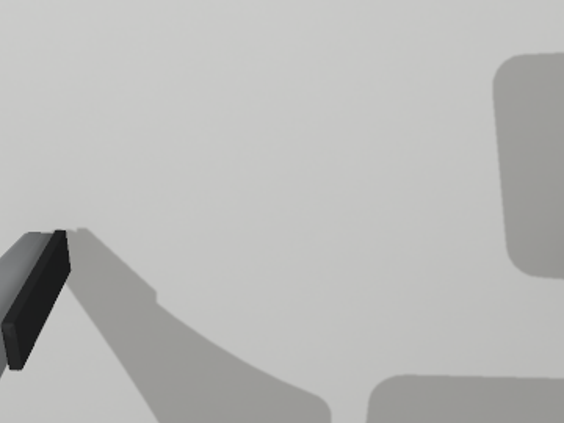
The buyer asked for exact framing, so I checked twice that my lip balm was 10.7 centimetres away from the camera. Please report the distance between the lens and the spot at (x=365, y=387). The spot at (x=365, y=387) sits about 14.1 centimetres away.
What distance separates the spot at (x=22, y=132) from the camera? It's roughly 11.7 centimetres from the lens.
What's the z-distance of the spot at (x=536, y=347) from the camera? It's roughly 13.5 centimetres from the lens.
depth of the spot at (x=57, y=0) That's 10.7 centimetres.
